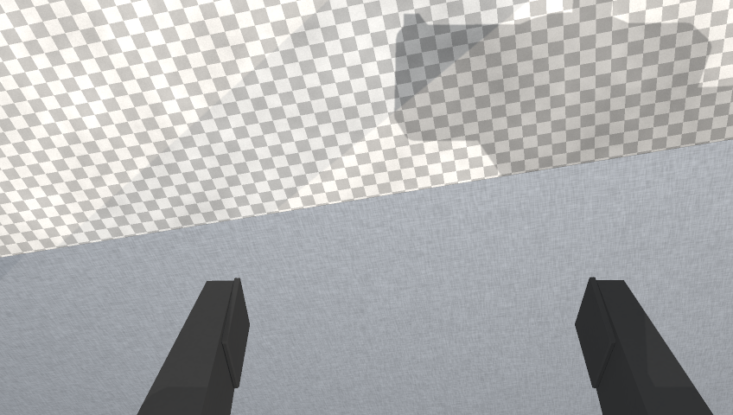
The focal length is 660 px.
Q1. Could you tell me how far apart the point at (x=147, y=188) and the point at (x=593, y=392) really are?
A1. 1.774 m

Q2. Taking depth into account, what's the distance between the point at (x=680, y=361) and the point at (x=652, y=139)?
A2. 1.626 m

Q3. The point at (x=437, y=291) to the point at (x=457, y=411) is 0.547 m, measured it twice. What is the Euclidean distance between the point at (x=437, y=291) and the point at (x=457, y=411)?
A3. 0.547 m

